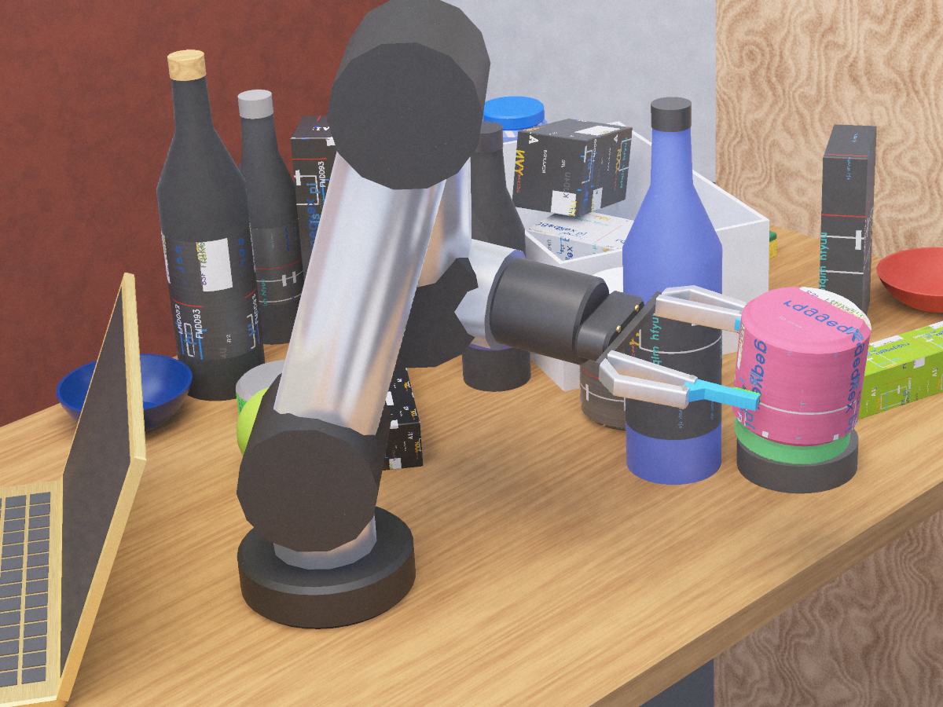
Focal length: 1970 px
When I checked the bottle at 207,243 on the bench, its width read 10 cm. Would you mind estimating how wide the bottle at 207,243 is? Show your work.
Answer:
Real span = 10.0 cm (your figure)
Answer: 10.0 cm
